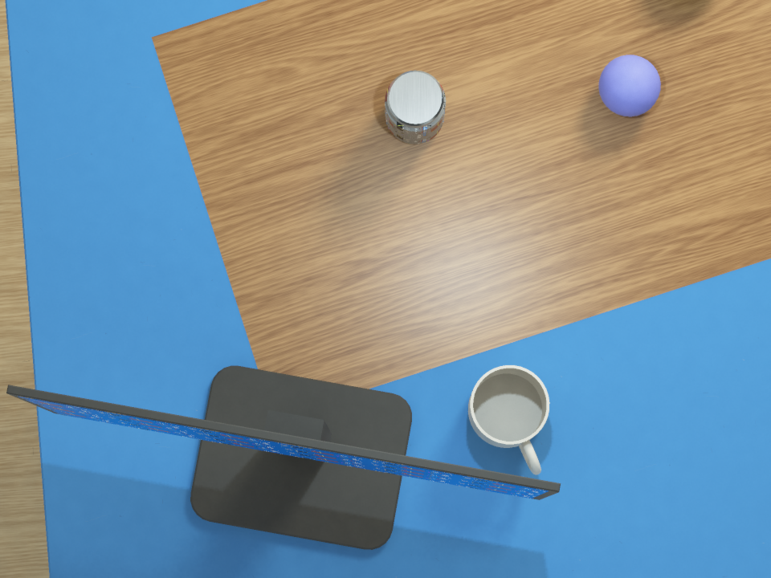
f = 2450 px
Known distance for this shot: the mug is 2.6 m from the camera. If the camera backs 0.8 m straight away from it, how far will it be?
3.4 m.
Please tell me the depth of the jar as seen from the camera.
2.5 m.
